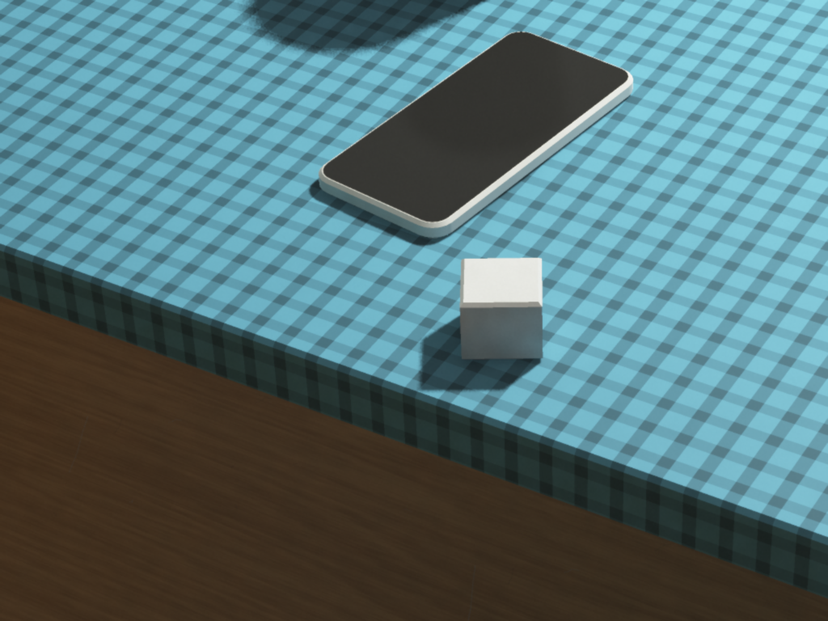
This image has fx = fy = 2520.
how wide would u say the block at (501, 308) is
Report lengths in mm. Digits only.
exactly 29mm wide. 29
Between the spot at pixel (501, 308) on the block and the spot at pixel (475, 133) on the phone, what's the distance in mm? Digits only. 136
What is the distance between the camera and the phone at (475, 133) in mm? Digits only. 1013
